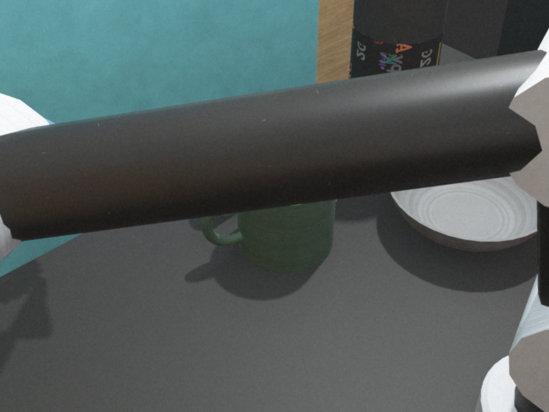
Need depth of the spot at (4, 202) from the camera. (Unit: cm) 42.4
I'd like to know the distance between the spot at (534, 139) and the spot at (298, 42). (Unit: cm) 85.1
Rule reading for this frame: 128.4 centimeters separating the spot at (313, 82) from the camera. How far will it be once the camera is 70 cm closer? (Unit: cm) 58.4
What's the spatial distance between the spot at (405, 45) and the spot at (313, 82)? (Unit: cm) 57.1
